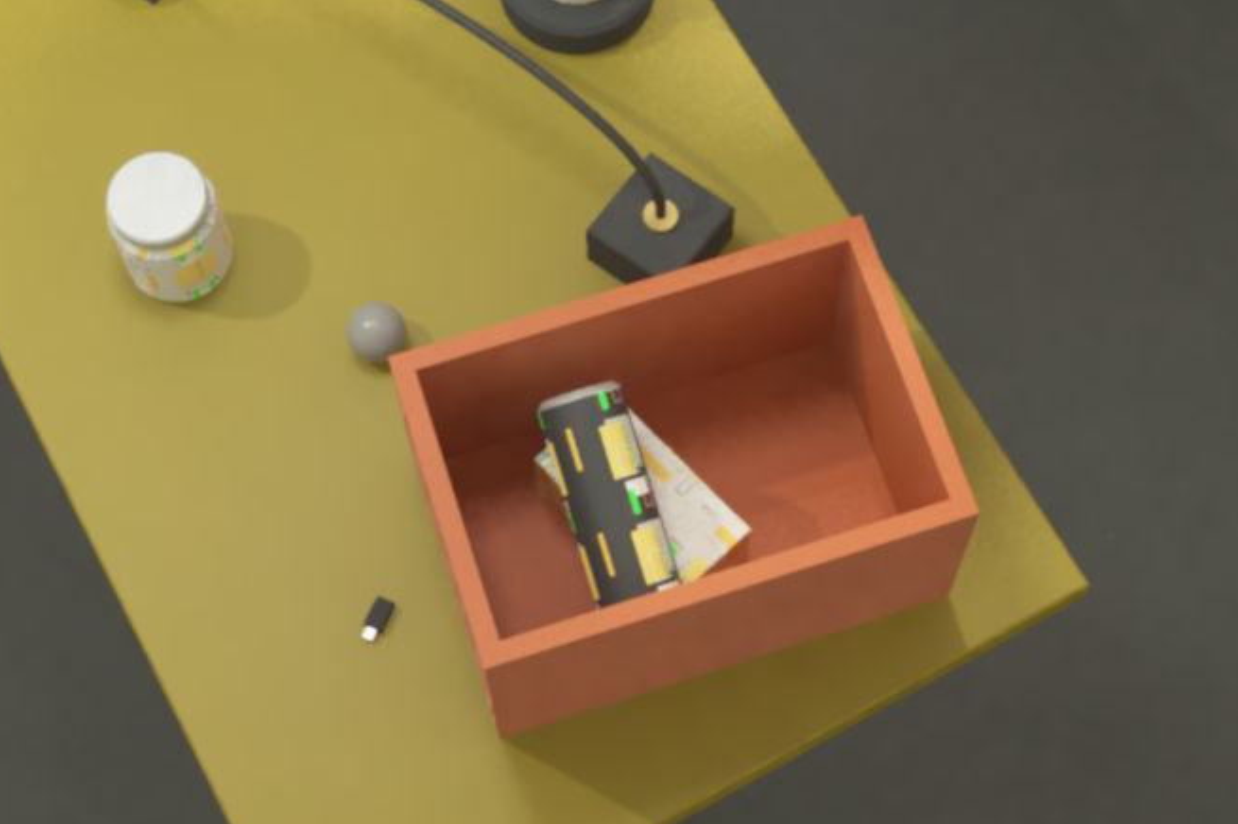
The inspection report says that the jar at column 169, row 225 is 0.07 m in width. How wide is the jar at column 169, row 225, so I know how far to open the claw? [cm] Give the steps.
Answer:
True size = 7.0 cm (from the question)
So the width is 7.0 cm.
